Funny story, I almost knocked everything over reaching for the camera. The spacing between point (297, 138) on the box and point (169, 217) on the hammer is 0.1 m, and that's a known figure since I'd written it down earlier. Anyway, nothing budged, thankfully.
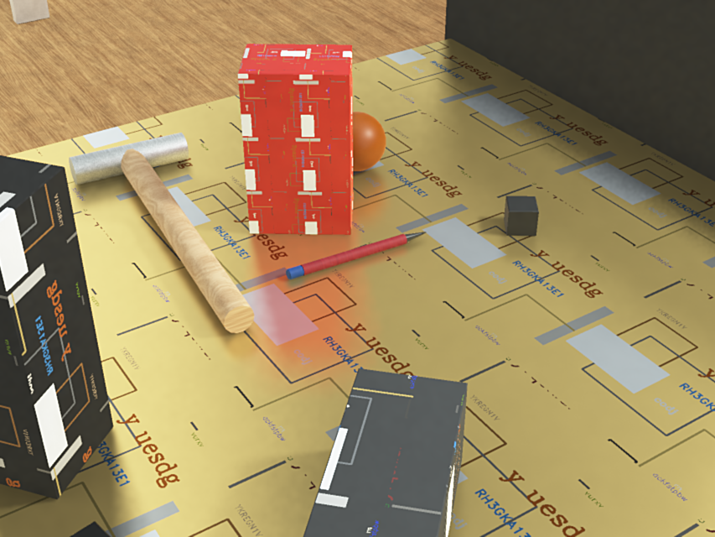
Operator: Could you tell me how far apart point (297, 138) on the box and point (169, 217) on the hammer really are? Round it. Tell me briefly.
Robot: The distance from point (297, 138) on the box to point (169, 217) on the hammer is 0.1 m.
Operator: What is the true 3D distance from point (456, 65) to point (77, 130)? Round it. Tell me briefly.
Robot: The Euclidean distance from point (456, 65) to point (77, 130) measures 1.5 m.
